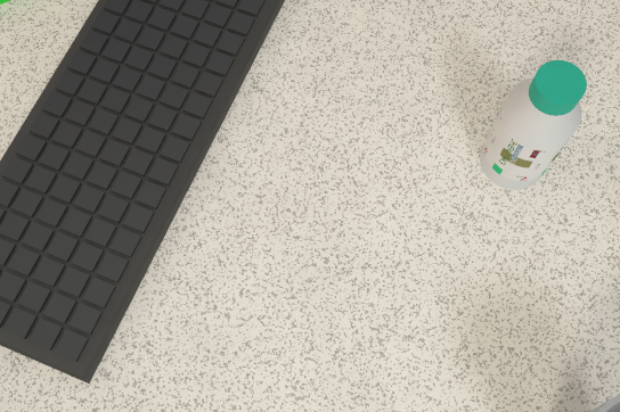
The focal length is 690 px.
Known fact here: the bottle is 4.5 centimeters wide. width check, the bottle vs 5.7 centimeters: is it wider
Nope.
